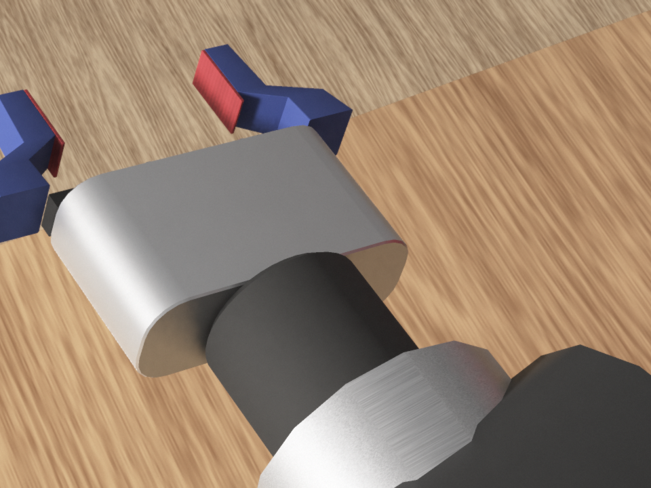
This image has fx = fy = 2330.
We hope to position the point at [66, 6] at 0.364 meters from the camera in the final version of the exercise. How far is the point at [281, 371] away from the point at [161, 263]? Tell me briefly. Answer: A string stretched from the point at [281, 371] to the point at [161, 263] would measure 0.049 meters.
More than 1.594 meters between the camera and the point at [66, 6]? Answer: Yes
